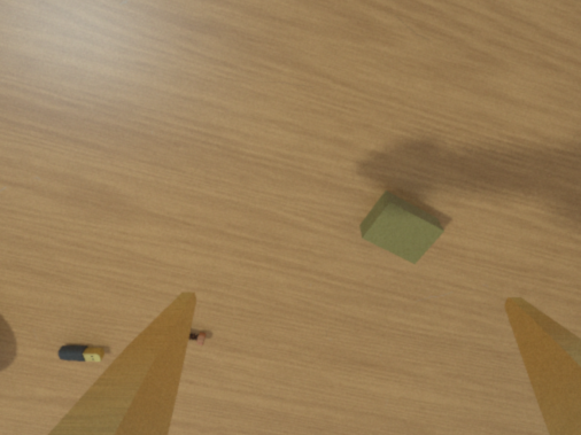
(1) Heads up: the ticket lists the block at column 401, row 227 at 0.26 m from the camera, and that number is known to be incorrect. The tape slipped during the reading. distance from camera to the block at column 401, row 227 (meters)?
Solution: Looks like 0.217 m.
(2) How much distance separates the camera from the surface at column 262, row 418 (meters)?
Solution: I'd estimate 0.339 m.
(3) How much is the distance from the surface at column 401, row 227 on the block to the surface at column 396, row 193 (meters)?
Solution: ~0.02 m
